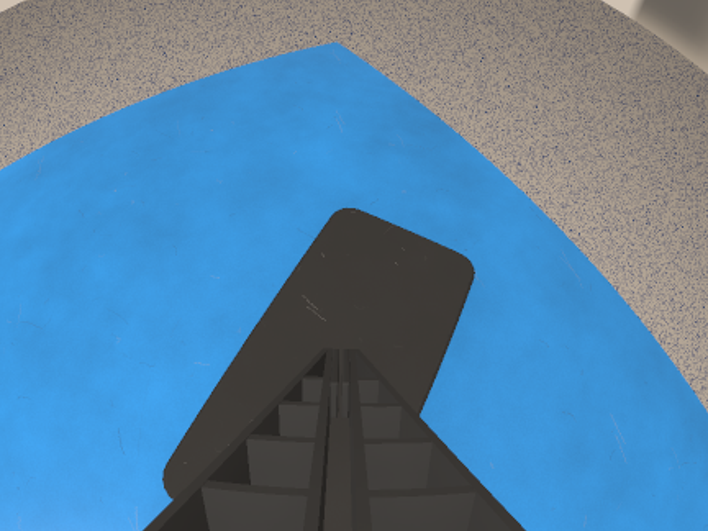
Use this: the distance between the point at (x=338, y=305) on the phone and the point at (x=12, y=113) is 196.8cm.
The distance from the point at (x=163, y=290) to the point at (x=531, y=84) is 184.8cm.
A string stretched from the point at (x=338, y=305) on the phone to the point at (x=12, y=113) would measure 196.8cm.
